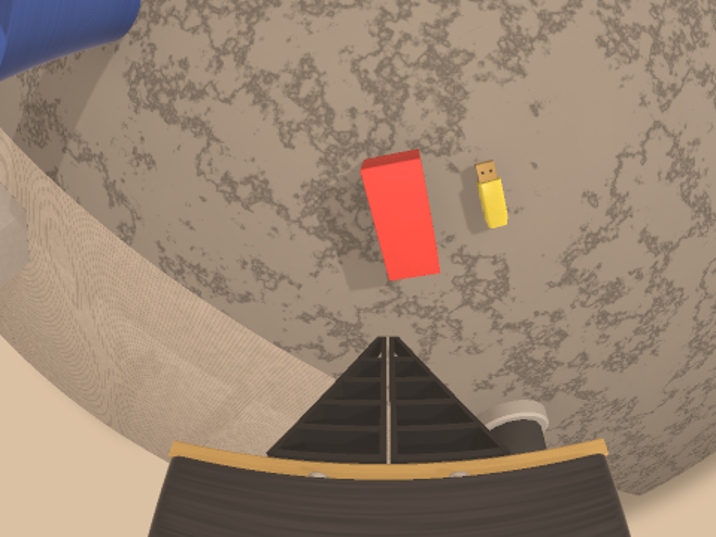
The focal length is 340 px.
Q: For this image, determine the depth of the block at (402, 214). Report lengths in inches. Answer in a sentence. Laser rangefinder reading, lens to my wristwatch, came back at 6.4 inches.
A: The depth of the block at (402, 214) is 7.9 inches.
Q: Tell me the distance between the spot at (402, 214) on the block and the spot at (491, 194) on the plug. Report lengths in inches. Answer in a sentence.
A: The spot at (402, 214) on the block and the spot at (491, 194) on the plug are 2.3 inches apart.
